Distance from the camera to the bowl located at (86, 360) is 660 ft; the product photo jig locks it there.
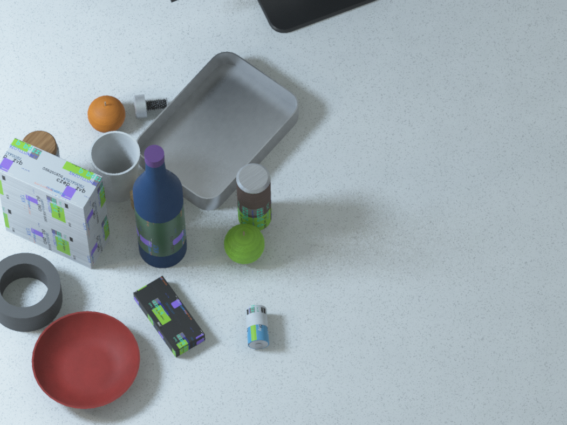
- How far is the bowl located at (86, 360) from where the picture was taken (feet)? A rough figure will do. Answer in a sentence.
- It looks closer to 17 ft, so I'd double-check that 660 ft.
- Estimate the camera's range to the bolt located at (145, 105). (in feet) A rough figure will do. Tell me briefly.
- 18 ft or so.
